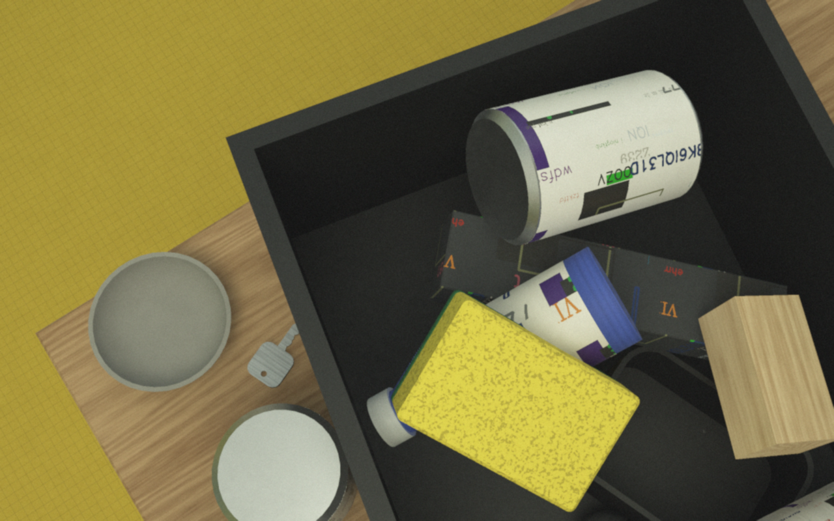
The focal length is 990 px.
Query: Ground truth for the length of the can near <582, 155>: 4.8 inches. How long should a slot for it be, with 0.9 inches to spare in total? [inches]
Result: 5.7 inches.
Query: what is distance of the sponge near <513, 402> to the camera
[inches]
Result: 18.3 inches.
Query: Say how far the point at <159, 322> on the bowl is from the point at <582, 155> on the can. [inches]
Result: 12.1 inches.
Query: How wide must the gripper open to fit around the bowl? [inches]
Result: 3.5 inches.
